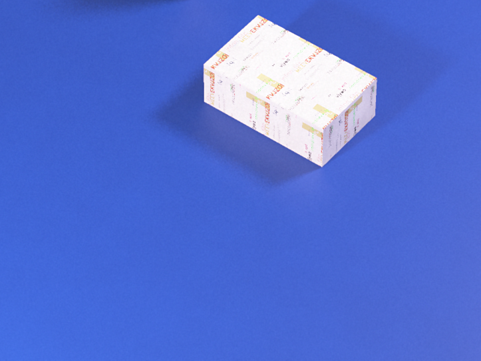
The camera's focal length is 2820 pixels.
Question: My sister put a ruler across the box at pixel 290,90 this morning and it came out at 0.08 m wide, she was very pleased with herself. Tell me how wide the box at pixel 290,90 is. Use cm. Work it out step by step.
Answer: True size ≈ 8.0 cm (from the question)
So the width is 8.0 cm.
